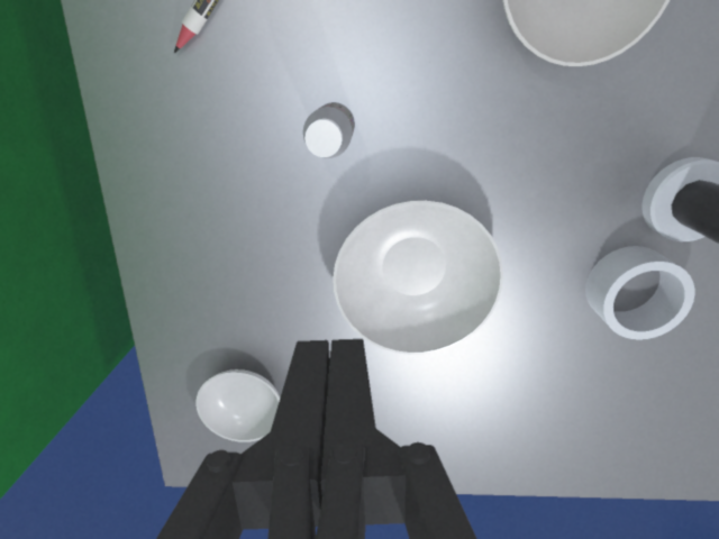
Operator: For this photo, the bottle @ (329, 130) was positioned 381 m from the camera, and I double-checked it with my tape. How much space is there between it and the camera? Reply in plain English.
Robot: Roughly 381 millimetres. The 381 m figure must have the wrong number or unit.
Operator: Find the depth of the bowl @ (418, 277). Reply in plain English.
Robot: Looks like 556 millimetres.
